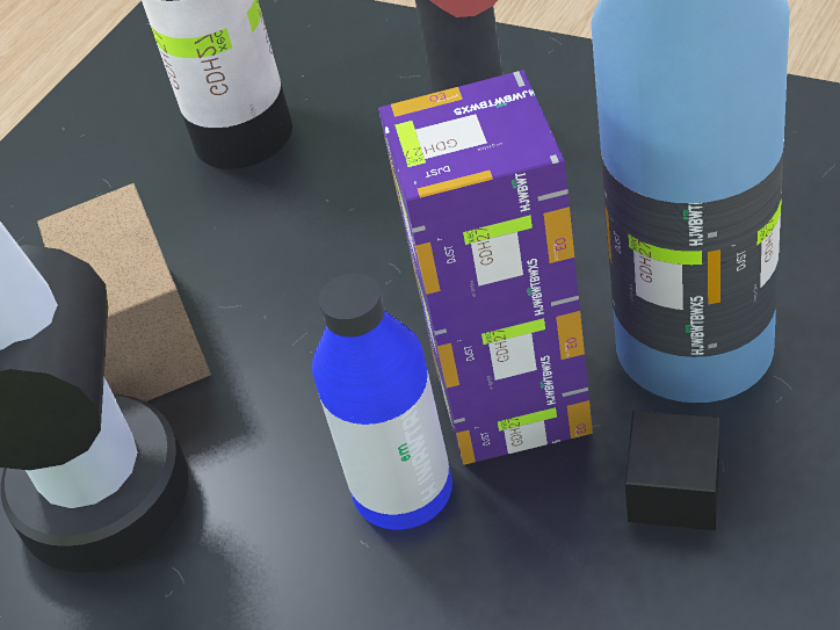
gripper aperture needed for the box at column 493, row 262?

0.077 m

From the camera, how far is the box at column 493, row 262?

0.646 m

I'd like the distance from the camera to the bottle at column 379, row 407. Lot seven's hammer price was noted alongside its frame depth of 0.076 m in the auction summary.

0.658 m

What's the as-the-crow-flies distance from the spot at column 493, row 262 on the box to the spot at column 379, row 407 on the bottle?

0.09 m

